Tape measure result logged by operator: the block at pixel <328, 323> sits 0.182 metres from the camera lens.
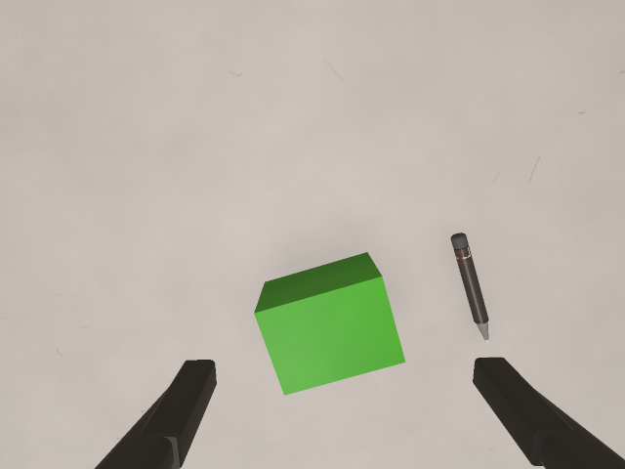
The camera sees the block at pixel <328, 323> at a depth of 0.182 metres.
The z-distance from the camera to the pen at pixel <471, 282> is 0.217 metres.
